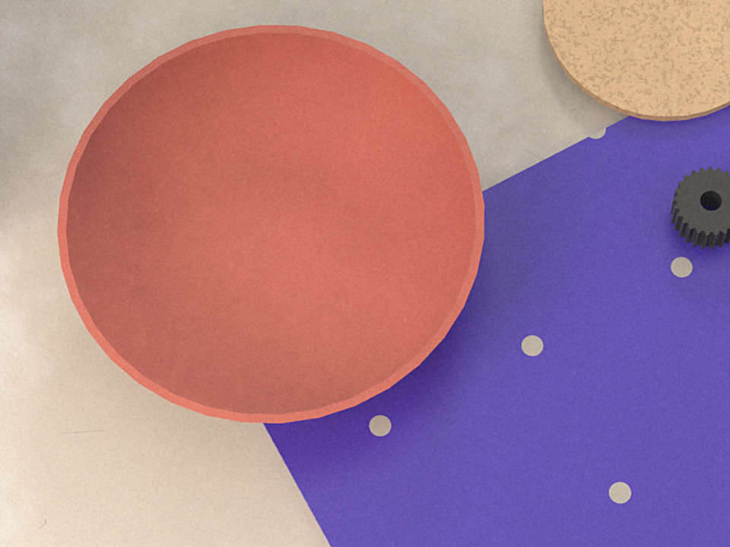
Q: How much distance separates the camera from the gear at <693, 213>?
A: 34.9 inches
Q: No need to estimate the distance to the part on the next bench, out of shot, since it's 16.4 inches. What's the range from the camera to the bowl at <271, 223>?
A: 35.5 inches
